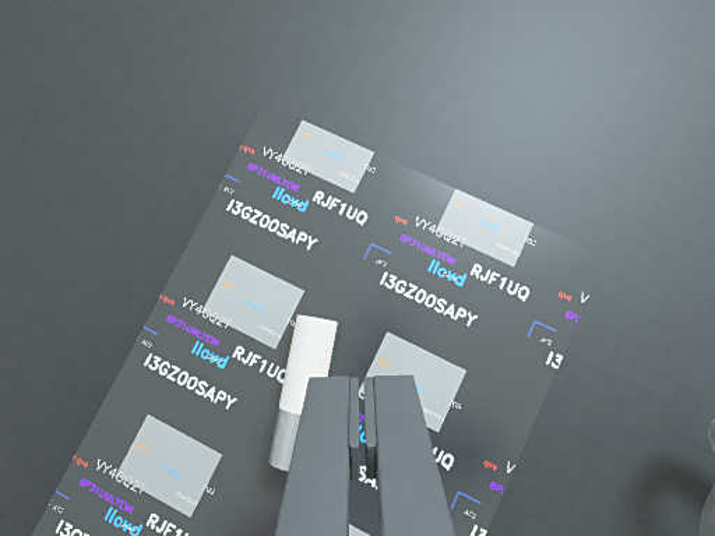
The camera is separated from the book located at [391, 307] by 17.1 centimetres.
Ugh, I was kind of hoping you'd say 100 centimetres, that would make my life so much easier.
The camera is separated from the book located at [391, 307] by 17.1 centimetres.
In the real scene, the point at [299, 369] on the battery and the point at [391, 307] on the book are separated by 4 centimetres, point to point.
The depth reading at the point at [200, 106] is 21.4 centimetres.
